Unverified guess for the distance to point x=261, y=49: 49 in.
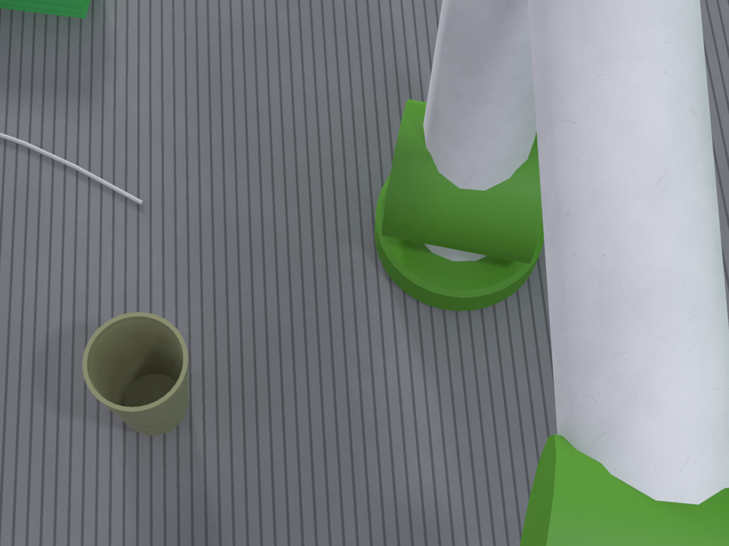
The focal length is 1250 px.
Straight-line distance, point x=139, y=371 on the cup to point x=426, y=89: 12.7 in.
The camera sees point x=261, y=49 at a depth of 39.8 in.
